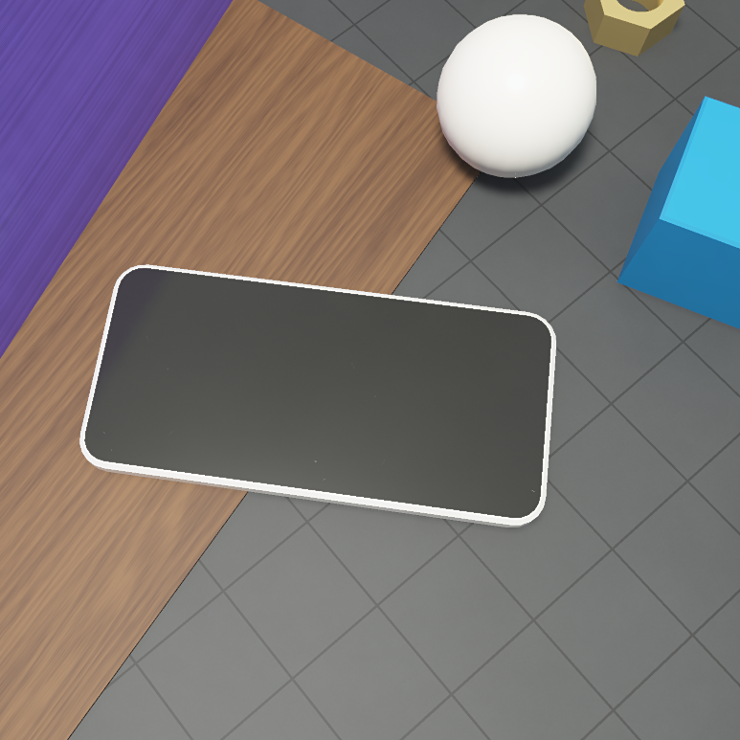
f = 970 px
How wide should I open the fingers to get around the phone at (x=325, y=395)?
around 7.8 cm
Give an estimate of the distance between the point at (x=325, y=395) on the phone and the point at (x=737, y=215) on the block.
around 14.7 cm
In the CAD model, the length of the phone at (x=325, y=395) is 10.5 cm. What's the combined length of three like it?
31.5 cm
